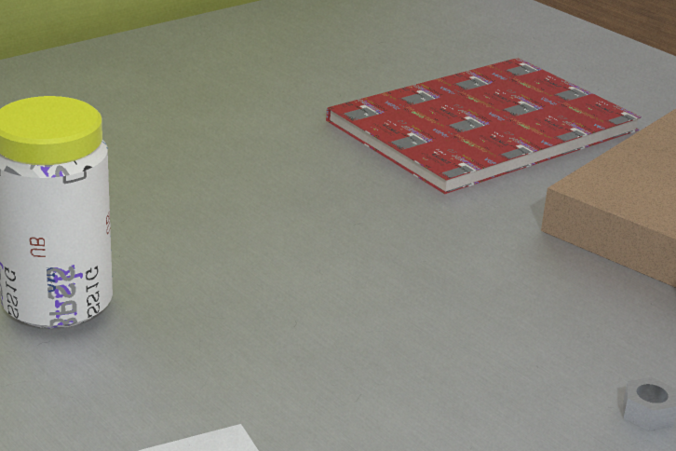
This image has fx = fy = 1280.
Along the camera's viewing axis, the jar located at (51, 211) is 67 cm out.
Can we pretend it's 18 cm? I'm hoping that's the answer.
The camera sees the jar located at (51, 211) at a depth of 67 cm.
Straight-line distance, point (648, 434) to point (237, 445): 21.1 cm.
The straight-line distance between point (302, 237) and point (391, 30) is 38 cm.
